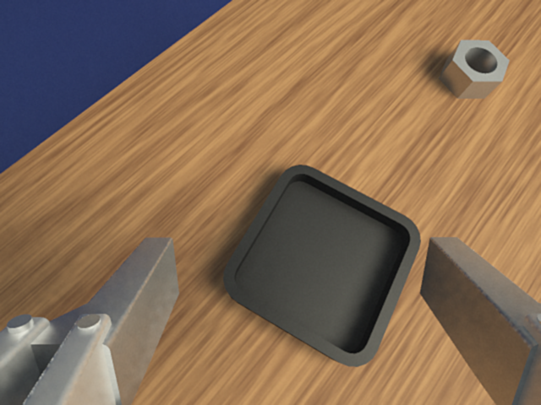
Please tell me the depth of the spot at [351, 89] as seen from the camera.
The depth of the spot at [351, 89] is 26.4 cm.
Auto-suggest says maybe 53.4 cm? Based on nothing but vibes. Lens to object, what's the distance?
The z-distance from the camera to the spot at [351, 89] is 26.4 cm.
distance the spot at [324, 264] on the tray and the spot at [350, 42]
As the crow flies, the spot at [324, 264] on the tray to the spot at [350, 42] is 18.6 cm.
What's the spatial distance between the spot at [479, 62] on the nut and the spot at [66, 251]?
As the crow flies, the spot at [479, 62] on the nut to the spot at [66, 251] is 32.8 cm.
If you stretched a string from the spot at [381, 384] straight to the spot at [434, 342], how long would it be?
Taking depth into account, the spot at [381, 384] and the spot at [434, 342] are 4.1 cm apart.
